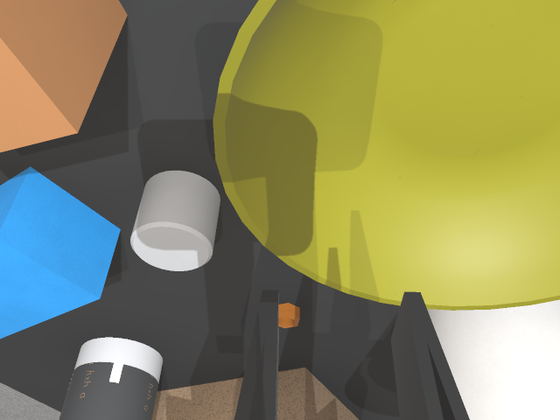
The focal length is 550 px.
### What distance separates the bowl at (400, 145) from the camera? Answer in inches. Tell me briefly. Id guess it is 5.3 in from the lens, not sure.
The range from the camera to the bowl at (400, 145) is 7.3 in.

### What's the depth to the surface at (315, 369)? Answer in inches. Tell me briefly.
Along the camera's viewing axis, the surface at (315, 369) is 13.2 in out.

